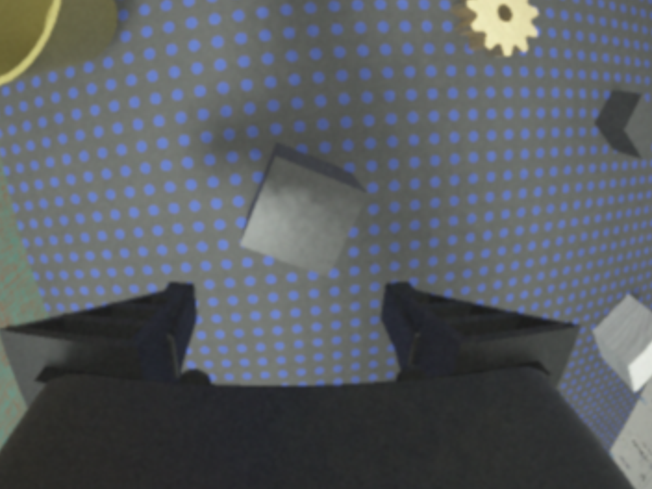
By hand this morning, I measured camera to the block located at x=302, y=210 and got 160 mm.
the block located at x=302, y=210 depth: 160 mm
